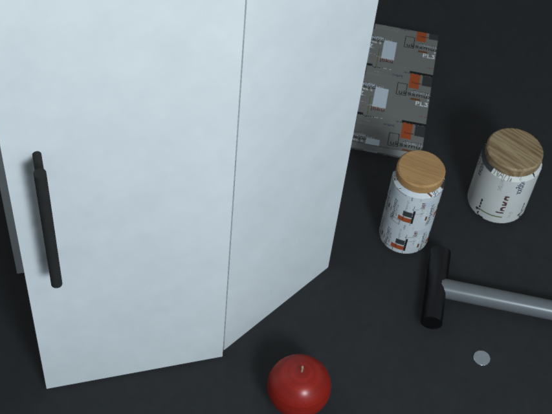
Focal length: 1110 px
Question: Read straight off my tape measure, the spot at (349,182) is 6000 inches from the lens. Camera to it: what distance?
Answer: It looks closer to 59 inches, so I'd double-check that 6000 inches.

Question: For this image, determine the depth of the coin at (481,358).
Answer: I'd estimate 52.8 inches.

